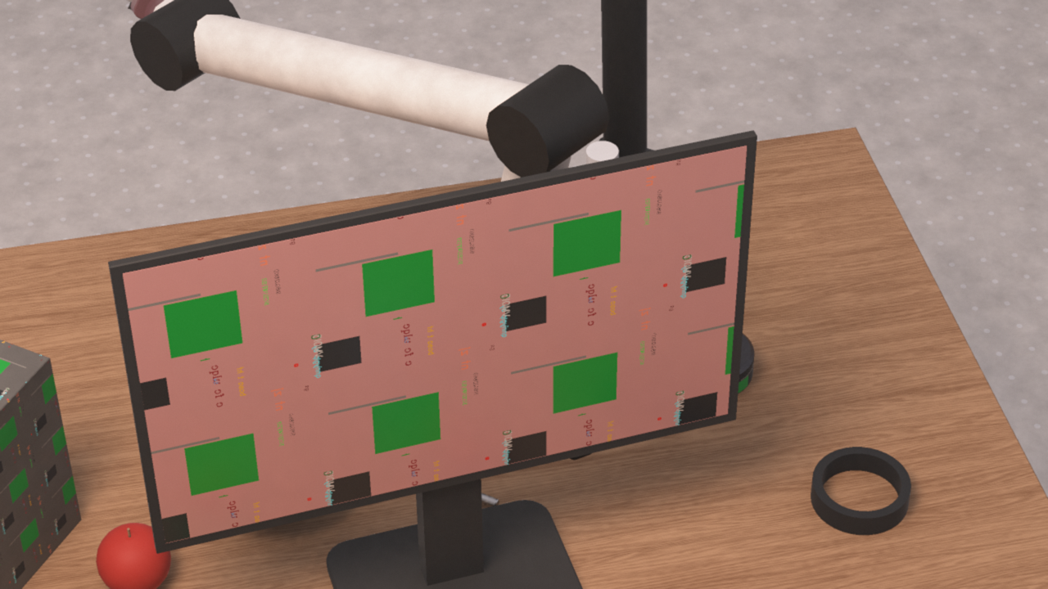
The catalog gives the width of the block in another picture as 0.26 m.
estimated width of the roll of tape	0.09 m
